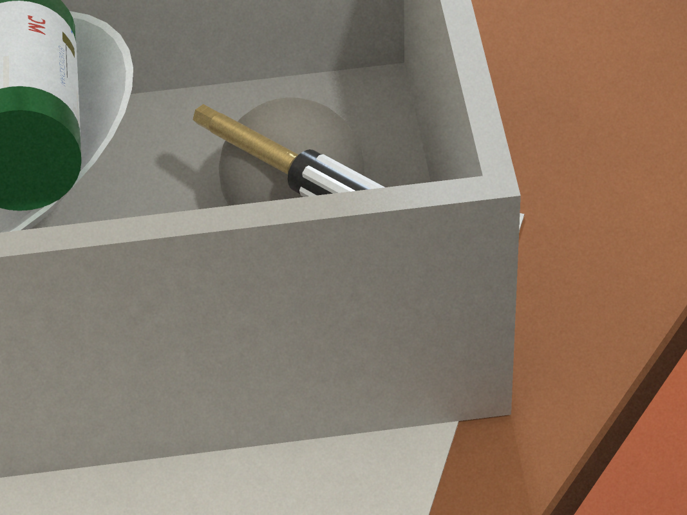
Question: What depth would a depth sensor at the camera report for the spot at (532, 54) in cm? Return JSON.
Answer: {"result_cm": 106.3}

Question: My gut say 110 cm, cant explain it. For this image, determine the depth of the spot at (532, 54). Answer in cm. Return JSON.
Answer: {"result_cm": 106.3}

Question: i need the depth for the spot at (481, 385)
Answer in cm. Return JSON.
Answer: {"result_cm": 91.9}

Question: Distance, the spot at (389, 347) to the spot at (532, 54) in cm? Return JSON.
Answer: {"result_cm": 21.6}

